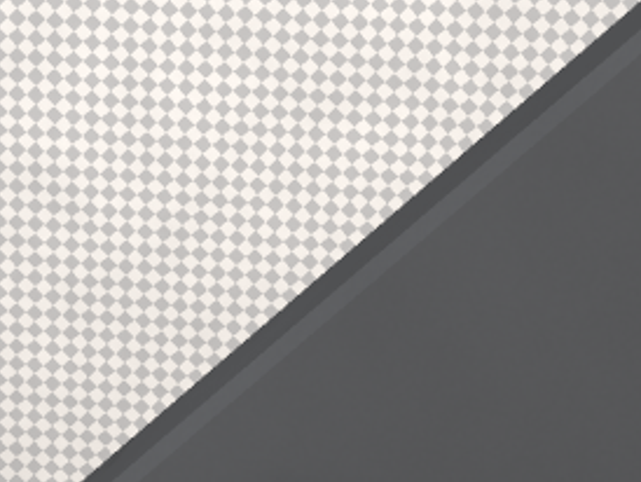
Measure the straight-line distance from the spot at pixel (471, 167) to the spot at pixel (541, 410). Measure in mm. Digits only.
32
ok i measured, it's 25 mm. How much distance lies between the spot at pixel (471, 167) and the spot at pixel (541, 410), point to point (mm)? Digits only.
25
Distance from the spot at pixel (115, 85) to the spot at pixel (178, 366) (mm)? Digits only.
199
